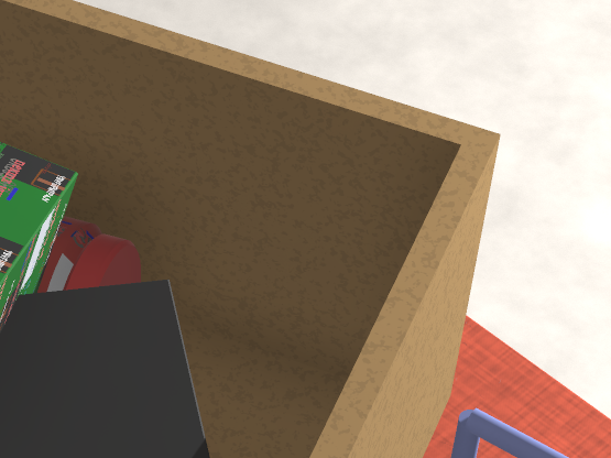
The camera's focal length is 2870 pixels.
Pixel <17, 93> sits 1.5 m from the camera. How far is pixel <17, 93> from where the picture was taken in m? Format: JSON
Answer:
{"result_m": 1.5}
